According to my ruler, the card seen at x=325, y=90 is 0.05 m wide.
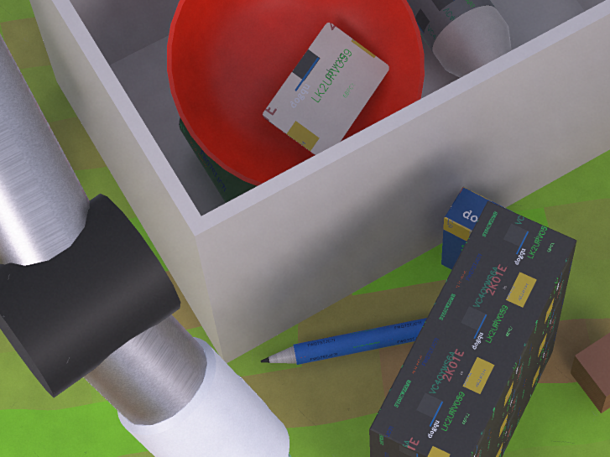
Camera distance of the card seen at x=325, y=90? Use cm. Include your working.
Real size = 5.0 cm (as stated)
Edges: (294, 68), (357, 113)
Size in the image = sqrt((357 - 294)**2 + (113 - 68)**2) = 77 px
Focal length ~ 1870 px
Distance = focal length * real size / size in the image = 1870 * 5.0 / 77 = 121.4 cm
